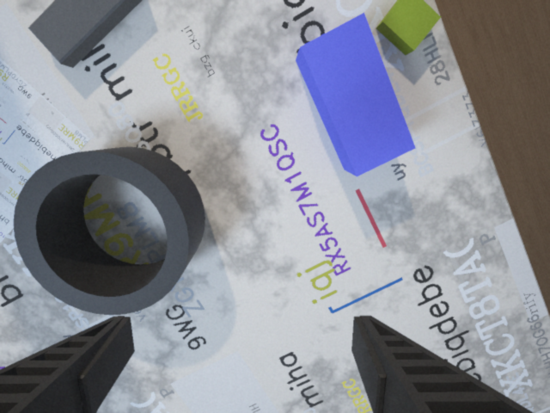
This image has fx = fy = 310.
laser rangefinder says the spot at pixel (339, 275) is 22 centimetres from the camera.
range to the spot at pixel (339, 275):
22 centimetres
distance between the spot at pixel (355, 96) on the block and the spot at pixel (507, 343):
22 centimetres
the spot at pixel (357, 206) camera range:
21 centimetres
